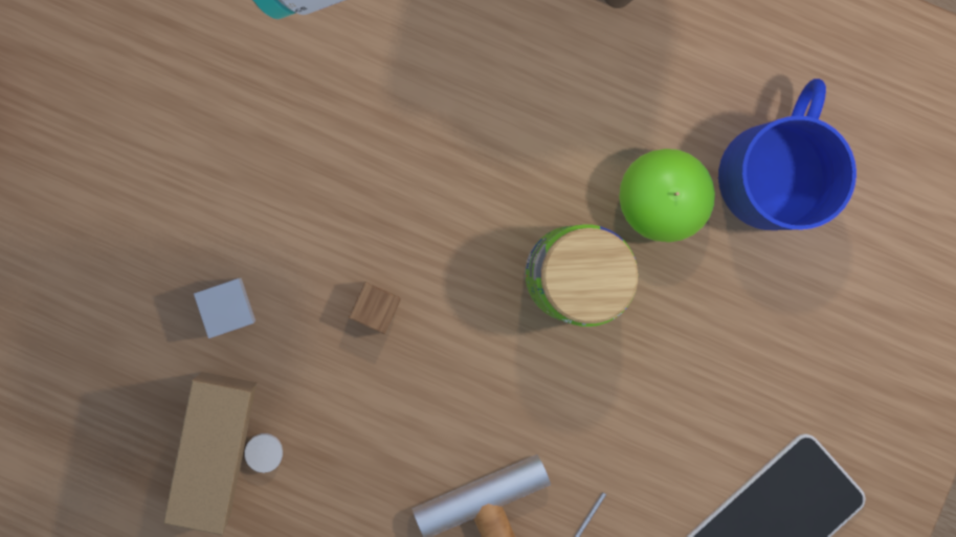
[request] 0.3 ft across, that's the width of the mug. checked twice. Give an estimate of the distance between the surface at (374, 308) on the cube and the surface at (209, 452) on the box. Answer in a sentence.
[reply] The distance from the surface at (374, 308) on the cube to the surface at (209, 452) on the box is 0.5 ft.
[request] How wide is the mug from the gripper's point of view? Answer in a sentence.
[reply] The span of the mug from edge to edge is 0.3 ft.
